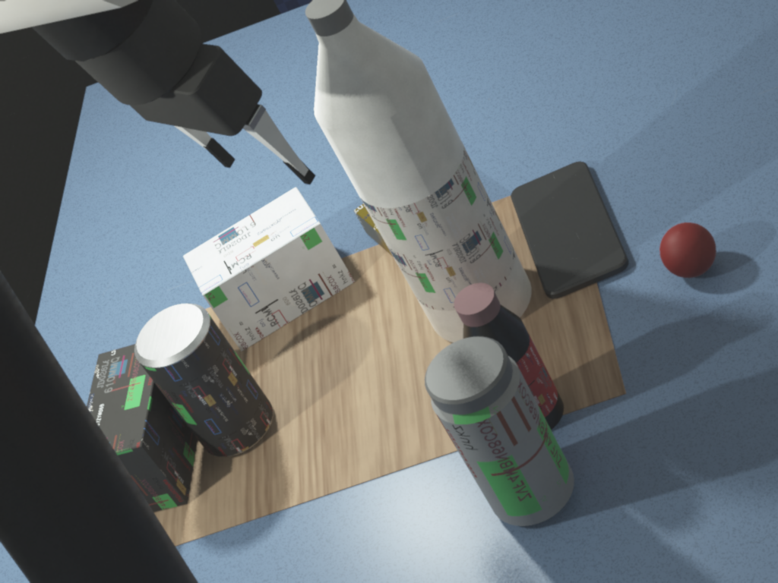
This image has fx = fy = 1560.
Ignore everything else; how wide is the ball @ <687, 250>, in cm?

4.2

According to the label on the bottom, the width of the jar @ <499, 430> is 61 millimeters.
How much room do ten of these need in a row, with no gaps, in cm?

61

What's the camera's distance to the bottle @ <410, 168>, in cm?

112.1

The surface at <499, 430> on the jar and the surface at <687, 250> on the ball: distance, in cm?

24.5

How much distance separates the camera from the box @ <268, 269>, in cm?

131.2

